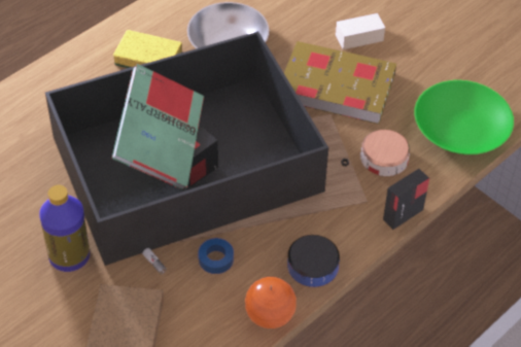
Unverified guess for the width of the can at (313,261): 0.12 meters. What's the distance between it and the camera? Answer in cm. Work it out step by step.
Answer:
Real span ≈ 8.3 cm
Endpoints: (287, 261), (339, 261)
Span in pixels = 339 - 287 = 52 px
Focal length ≈ 1150 px
Depth = focal length × real span / span in pixels = 1150 × 8.3 / 52 = 183.6 cm
